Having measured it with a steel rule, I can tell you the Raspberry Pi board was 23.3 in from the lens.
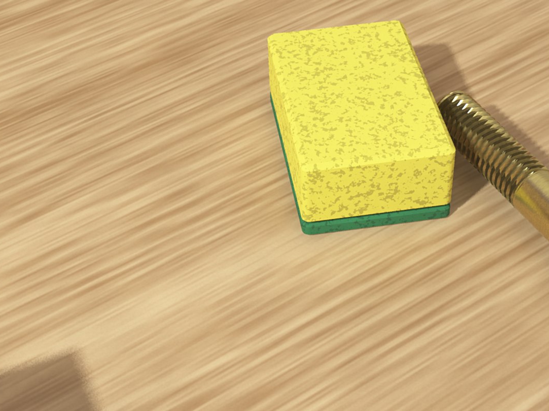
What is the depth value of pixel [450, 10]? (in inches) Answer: 22.1
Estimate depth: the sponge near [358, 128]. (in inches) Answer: 17.3
